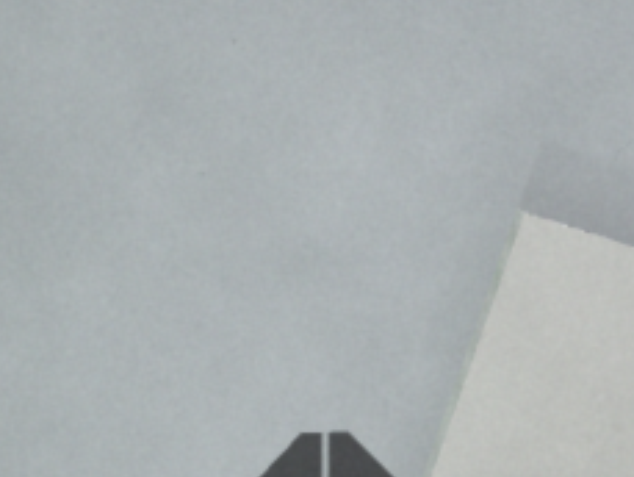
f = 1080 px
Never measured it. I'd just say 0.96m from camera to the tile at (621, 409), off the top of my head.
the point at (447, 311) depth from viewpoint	0.265m.
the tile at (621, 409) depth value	0.263m.
